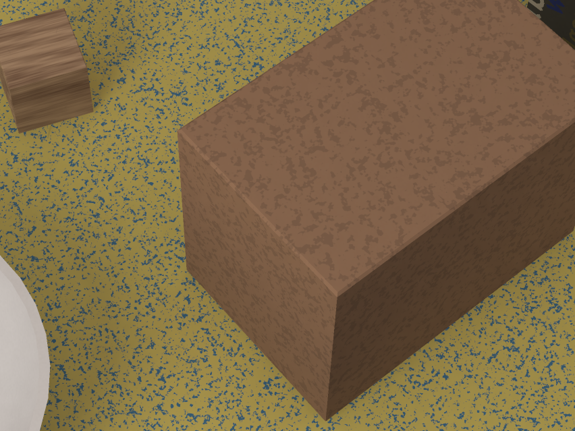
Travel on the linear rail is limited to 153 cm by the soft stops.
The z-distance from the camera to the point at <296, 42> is 58 cm.
